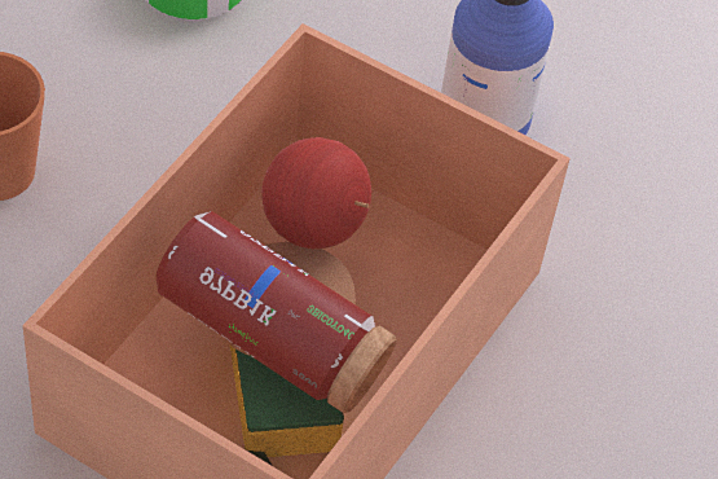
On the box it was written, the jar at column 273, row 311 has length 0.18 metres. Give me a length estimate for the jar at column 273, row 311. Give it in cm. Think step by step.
Actual size = 18.0 cm (given)
Answer: 18.0 cm
